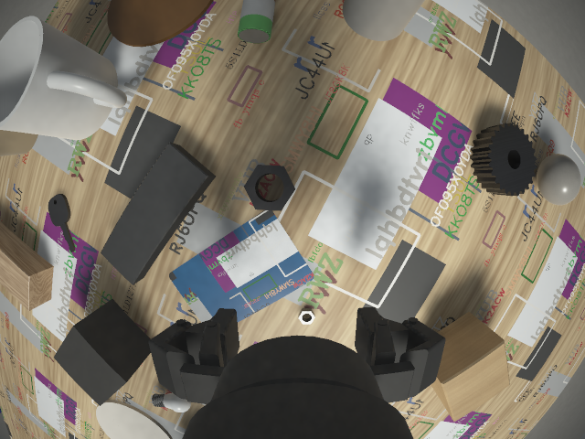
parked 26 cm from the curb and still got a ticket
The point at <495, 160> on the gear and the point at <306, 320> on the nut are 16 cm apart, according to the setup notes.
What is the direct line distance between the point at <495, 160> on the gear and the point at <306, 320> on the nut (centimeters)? 16
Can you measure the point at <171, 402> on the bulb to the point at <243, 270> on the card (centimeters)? 12.6
